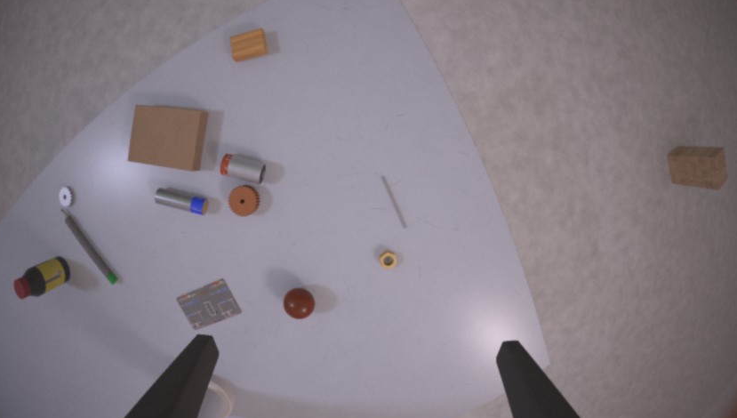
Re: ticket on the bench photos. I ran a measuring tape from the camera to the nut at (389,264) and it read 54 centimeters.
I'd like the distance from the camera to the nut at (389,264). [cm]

54 centimeters

